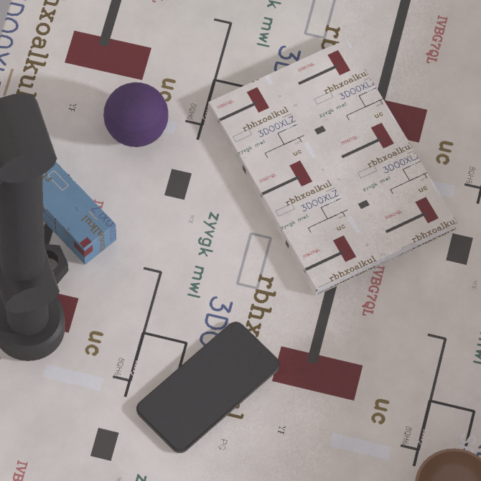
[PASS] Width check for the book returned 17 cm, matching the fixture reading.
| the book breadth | 17 cm |
